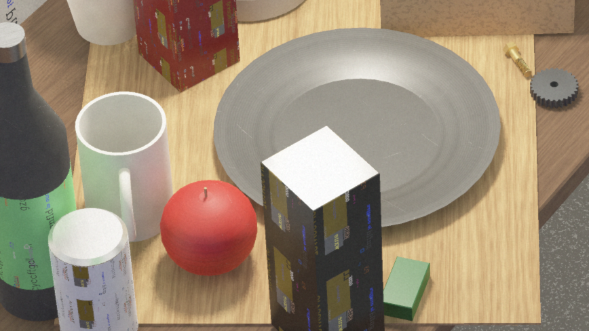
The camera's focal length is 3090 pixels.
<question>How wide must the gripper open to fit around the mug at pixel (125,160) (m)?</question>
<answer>~0.08 meters</answer>
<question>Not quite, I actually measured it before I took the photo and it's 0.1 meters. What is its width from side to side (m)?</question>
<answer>0.1 meters</answer>
